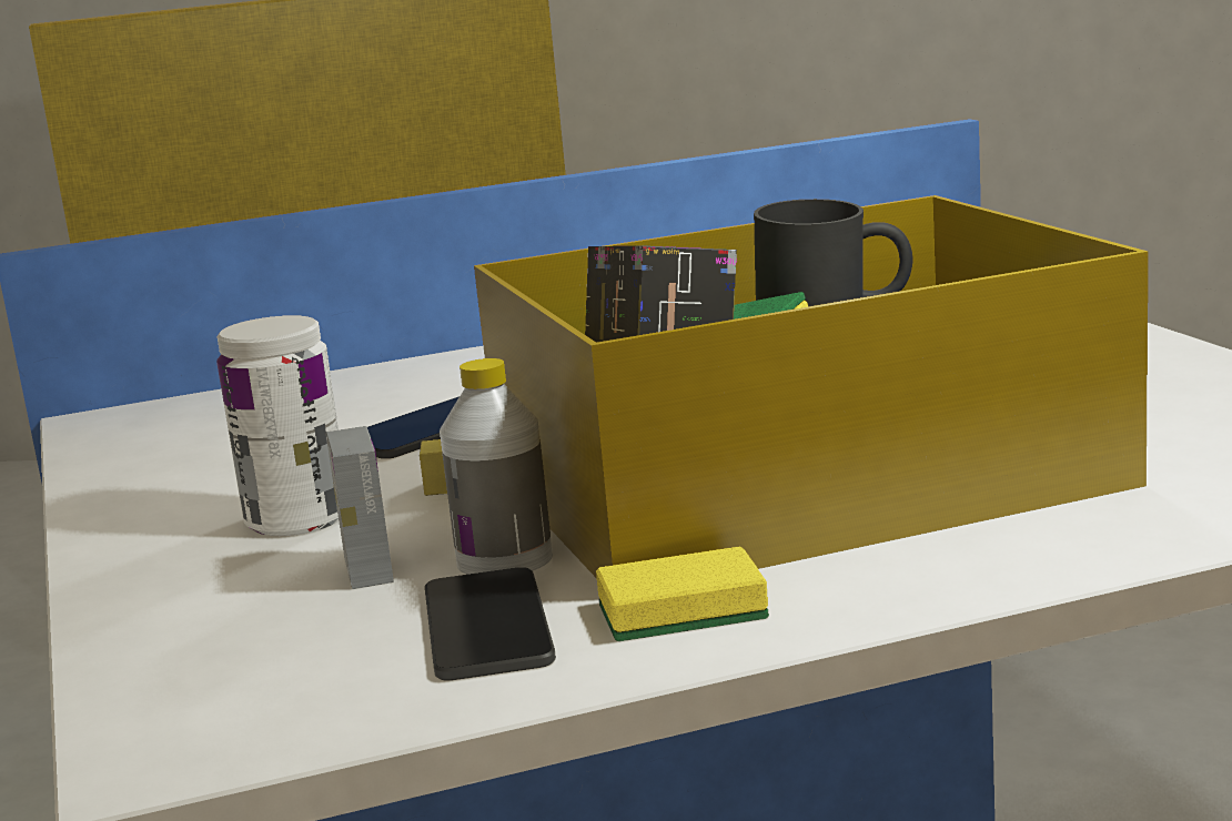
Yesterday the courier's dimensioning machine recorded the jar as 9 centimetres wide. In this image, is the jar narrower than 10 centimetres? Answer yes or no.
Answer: yes
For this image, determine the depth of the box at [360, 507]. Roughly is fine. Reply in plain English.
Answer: Depth: 132 centimetres.
